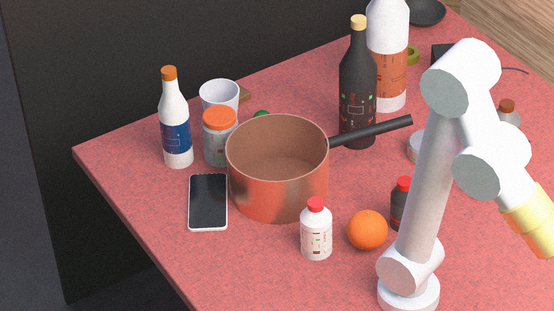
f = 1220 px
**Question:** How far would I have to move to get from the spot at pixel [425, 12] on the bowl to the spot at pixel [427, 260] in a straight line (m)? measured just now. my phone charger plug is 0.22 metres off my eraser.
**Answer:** 0.91 metres

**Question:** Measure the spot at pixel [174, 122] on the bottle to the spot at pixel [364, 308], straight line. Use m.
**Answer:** 0.54 metres

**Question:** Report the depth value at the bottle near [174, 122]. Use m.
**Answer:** 2.39 metres

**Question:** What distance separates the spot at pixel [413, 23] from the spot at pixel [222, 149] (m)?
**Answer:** 0.61 metres

